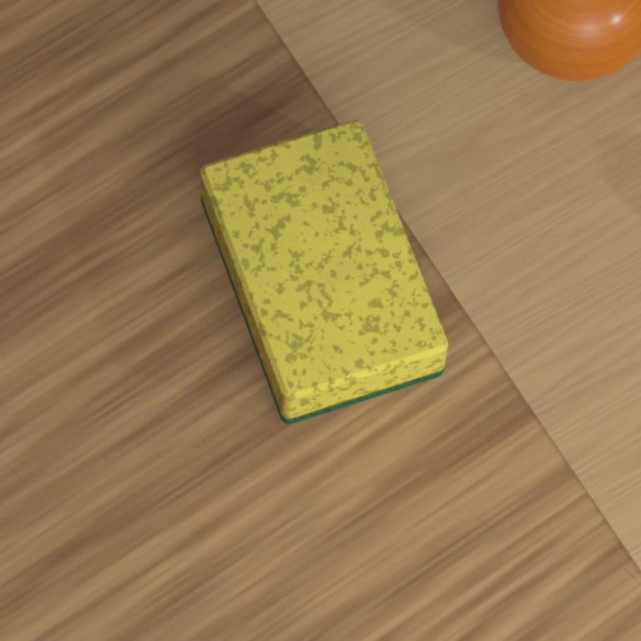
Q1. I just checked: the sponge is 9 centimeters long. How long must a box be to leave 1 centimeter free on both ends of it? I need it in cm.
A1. 11

